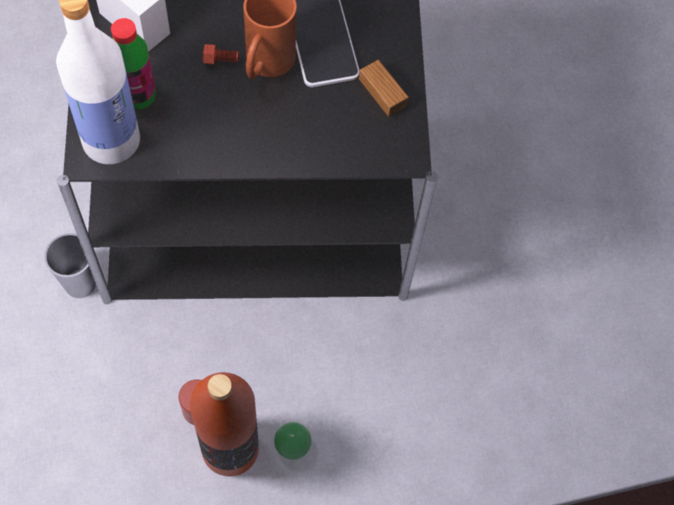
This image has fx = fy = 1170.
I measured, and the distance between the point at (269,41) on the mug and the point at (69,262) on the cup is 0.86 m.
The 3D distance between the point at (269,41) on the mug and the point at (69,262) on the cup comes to 0.86 m.
